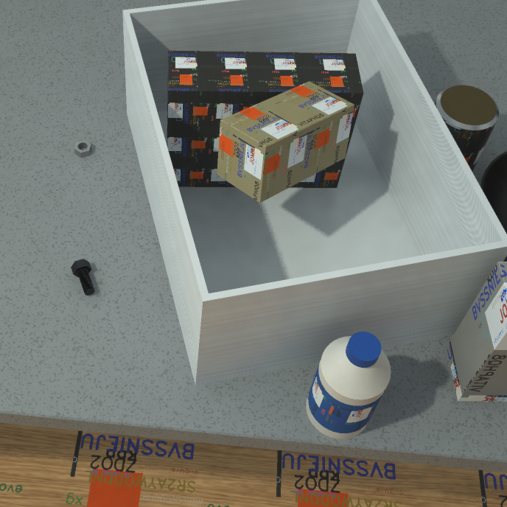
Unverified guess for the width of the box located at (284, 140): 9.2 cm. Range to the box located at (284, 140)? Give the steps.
Actual size ≈ 9.1 cm
Edges: (264, 100), (305, 177)
Apparent size = √((305 - 264)² + (177 - 100)²) = 87 px
Focal length ≈ 820 px
Distance = focal length × actual size / apparent size = 820 × 9.1 / 87 = 85.8 cm
